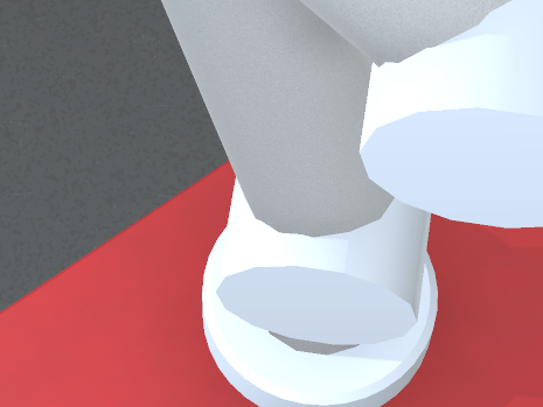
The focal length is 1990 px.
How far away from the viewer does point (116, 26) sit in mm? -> 2142mm.
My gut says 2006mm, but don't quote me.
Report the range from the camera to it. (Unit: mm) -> 2142mm.
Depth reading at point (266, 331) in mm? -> 971mm.
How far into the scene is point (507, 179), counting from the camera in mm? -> 658mm.
